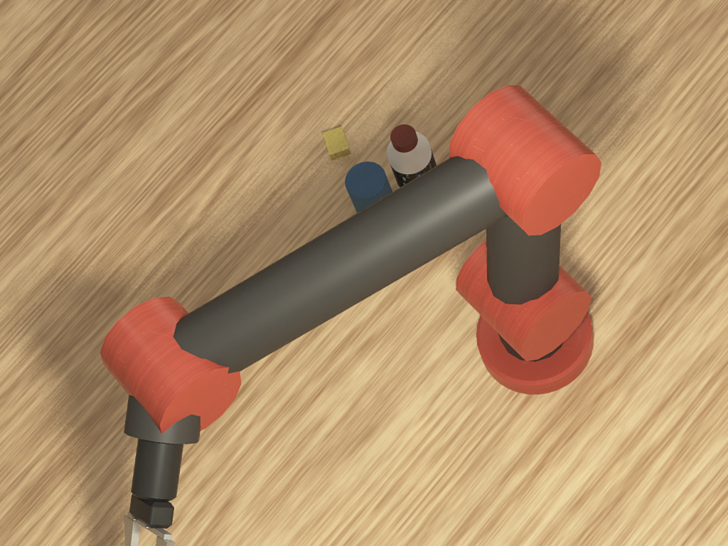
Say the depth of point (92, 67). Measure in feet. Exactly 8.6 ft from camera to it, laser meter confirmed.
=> 8.6
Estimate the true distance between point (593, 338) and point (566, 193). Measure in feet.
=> 1.4
